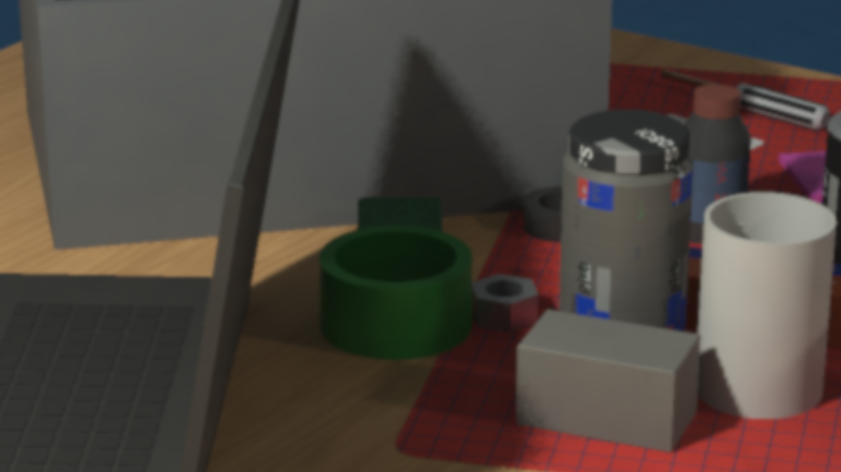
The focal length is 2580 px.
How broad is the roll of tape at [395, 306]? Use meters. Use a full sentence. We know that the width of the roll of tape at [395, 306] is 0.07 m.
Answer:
Measured across, the roll of tape at [395, 306] comes to 0.07 m.
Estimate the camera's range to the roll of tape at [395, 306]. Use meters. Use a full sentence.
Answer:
The distance from the camera to the roll of tape at [395, 306] is 1.18 m.
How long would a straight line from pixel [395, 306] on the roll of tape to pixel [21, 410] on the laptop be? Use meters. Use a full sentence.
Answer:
The Euclidean distance from pixel [395, 306] on the roll of tape to pixel [21, 410] on the laptop measures 0.18 m.
